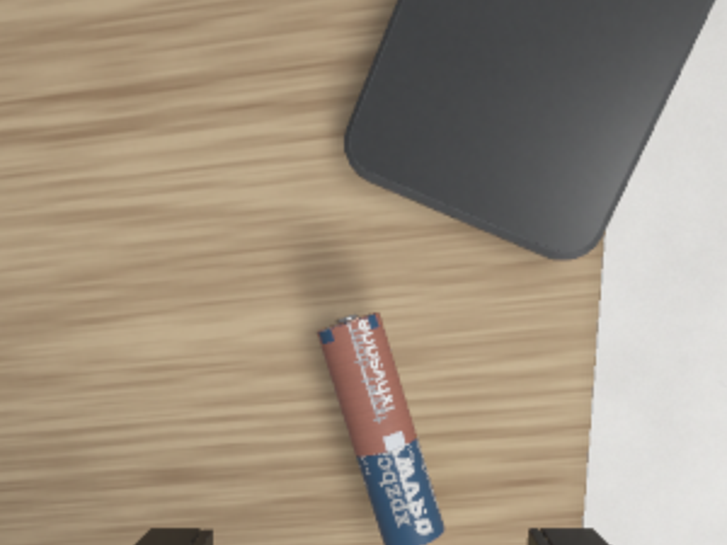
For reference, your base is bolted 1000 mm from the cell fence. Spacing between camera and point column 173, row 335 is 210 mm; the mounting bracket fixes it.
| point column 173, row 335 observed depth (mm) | 210 |
